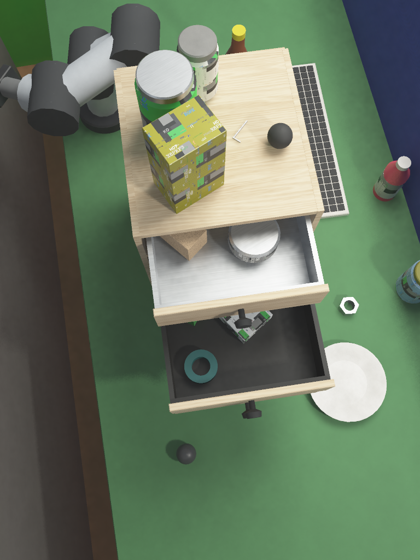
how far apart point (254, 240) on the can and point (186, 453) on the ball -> 508 millimeters
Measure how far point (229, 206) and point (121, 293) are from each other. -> 513 millimeters
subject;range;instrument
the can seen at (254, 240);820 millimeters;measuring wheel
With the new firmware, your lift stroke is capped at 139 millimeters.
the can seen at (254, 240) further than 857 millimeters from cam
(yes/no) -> no
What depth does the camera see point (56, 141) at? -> 2057 millimeters
